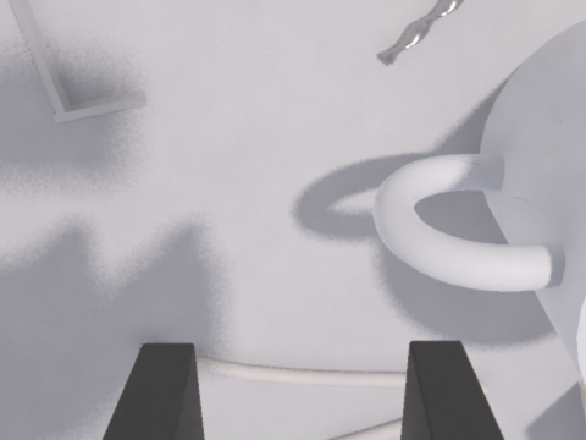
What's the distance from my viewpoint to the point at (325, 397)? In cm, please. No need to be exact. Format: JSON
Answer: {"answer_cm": 25}
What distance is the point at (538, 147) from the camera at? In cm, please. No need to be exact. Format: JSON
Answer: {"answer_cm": 16}
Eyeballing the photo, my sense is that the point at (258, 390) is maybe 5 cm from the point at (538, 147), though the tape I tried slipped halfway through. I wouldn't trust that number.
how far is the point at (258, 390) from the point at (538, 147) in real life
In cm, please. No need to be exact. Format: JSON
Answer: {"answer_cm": 14}
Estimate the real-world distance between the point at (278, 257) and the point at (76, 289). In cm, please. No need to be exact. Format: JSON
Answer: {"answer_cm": 7}
